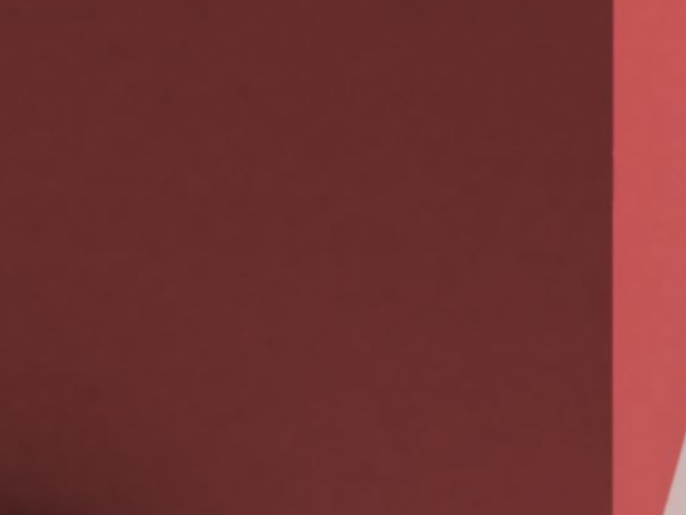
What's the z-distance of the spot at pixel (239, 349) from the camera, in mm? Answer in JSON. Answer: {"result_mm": 599}
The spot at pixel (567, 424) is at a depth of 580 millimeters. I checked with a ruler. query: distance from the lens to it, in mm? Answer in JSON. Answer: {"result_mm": 580}
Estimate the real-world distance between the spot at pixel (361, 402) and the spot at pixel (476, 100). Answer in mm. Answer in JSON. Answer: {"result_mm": 99}
